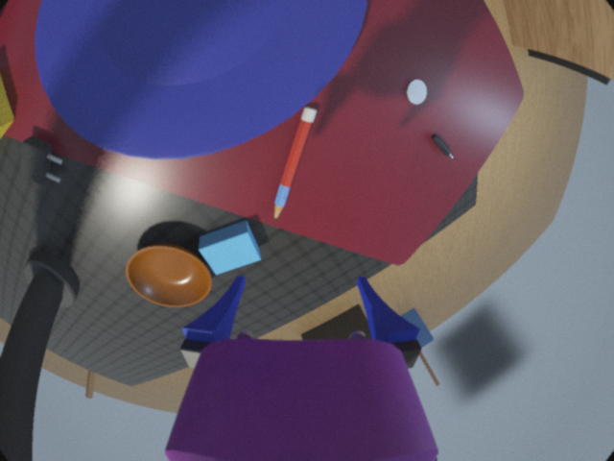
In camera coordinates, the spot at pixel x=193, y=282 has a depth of 244 mm.
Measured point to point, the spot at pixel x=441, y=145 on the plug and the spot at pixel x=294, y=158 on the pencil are 170 mm apart.
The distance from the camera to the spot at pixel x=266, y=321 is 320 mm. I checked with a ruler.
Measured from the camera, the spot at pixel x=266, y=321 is 320 mm away.
